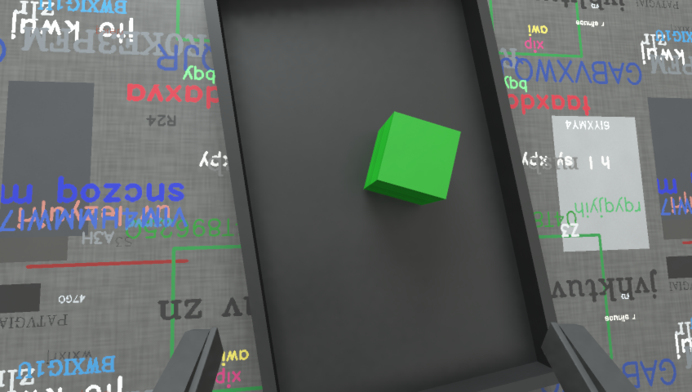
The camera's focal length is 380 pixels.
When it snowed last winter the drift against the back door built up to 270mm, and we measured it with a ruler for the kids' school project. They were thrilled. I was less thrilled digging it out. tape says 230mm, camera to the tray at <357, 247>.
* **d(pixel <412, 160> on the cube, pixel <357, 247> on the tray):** 63mm
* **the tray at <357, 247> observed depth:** 230mm
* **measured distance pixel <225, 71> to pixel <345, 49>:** 76mm
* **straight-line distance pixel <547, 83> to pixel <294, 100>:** 174mm
